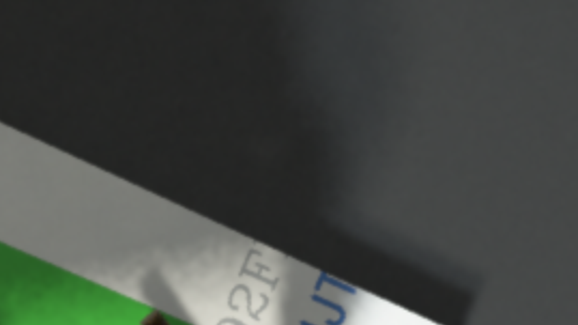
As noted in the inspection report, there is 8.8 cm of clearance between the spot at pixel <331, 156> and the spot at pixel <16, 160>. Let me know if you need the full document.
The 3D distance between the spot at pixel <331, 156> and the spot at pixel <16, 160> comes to 8.8 cm.
